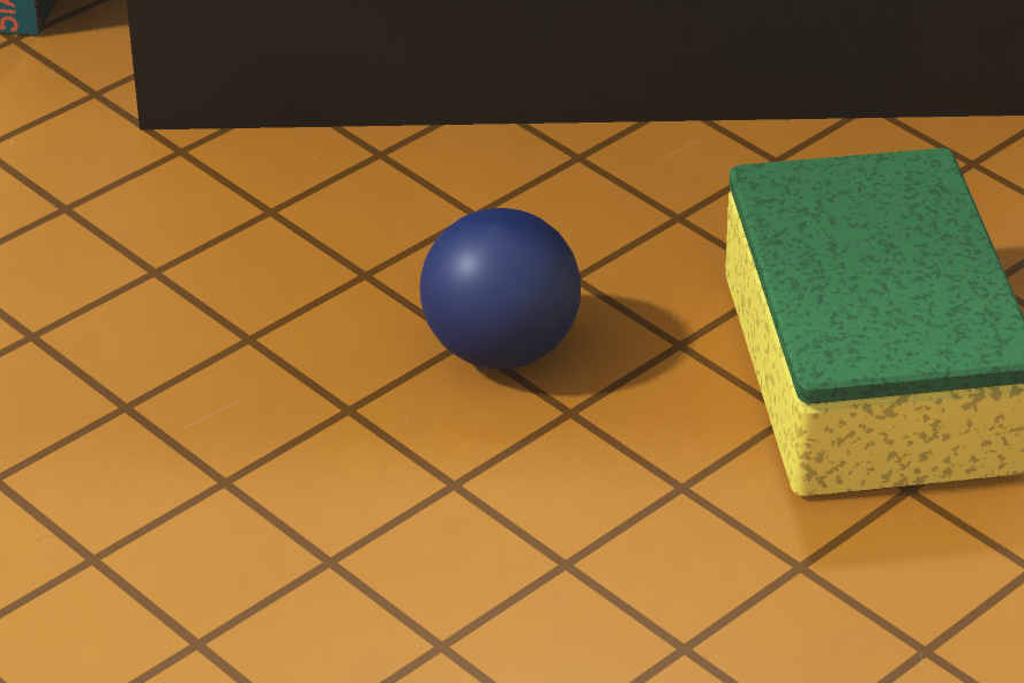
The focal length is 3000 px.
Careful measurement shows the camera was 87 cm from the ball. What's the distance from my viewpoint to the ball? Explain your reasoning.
Distance = 87.0 cm (from the question)
No estimate is needed, so the answer is 87.0 cm.
